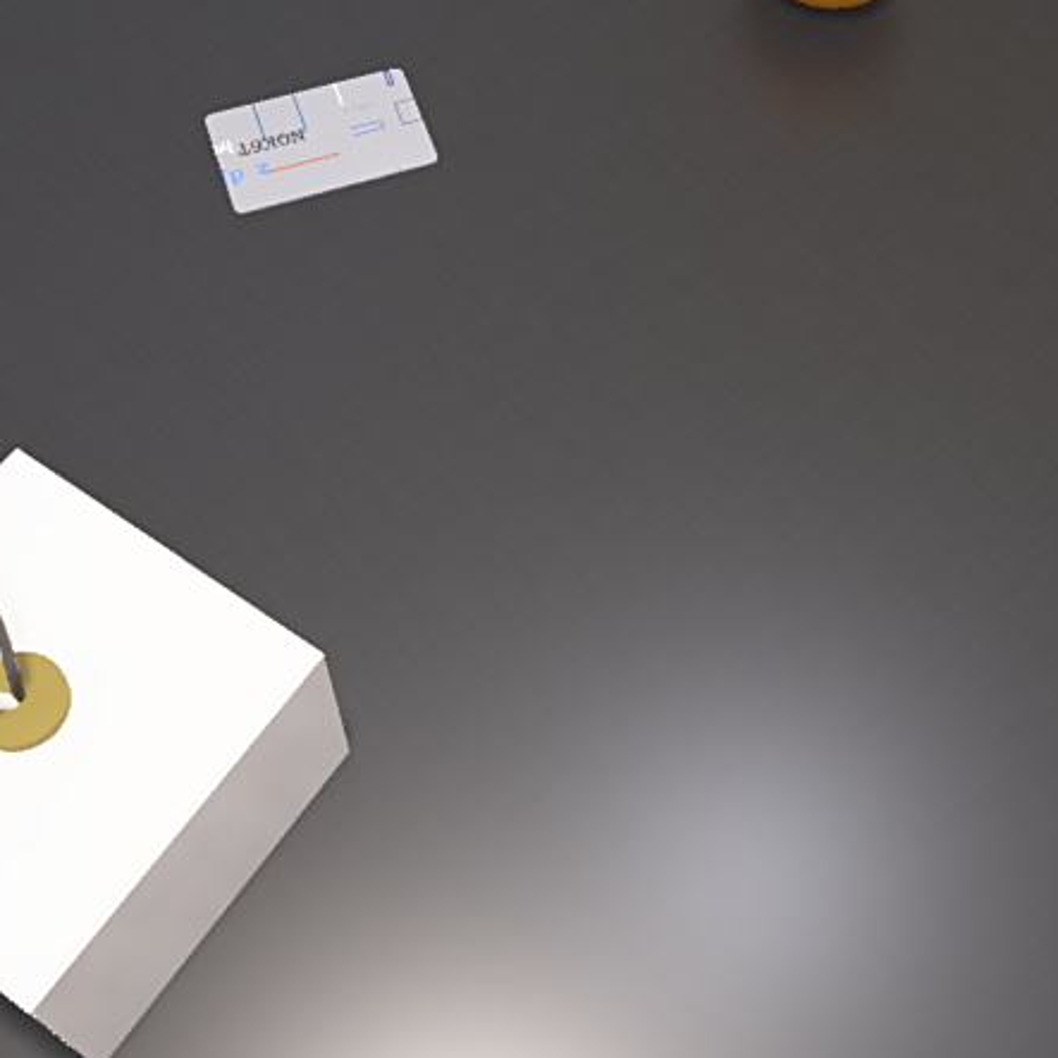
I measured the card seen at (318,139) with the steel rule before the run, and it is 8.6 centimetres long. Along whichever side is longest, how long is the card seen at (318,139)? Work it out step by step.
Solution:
Real size ≈ 8.6 cm (given)
No estimate is needed, so the answer is 8.6 cm.
